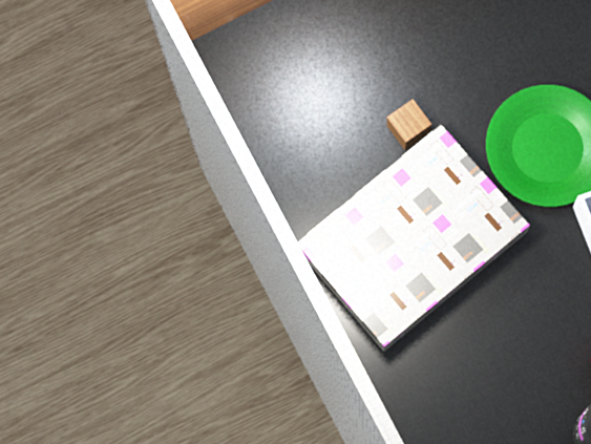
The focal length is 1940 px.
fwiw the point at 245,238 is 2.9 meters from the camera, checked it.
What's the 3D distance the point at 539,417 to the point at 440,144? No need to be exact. Approximately 0.4 meters
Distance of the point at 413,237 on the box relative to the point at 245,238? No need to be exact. Approximately 0.5 meters
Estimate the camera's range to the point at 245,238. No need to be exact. 2.9 meters
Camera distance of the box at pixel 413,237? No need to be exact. Approximately 2.4 meters
